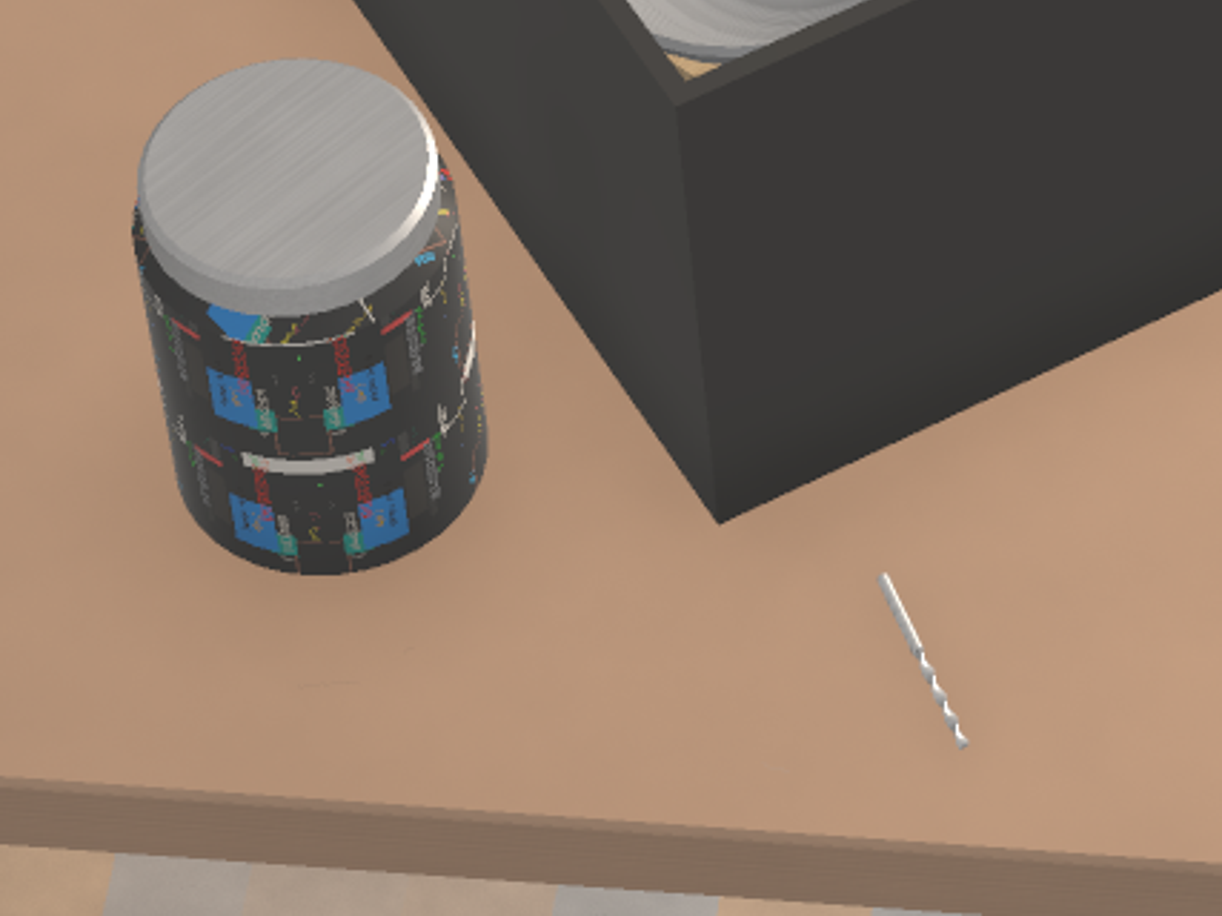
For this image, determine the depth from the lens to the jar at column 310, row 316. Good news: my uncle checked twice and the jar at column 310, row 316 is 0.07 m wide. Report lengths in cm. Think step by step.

Physical size = 7.0 cm, as given
Edge pixels: (153, 339), (467, 294)
Size in pixels = √((467 − 153)² + (339 − 294)²) = 317 px
Focal length ≈ 8240 px
Distance from the camera = focal length × physical size / size in pixels = 8240 × 7.0 / 317 = 182.0 cm
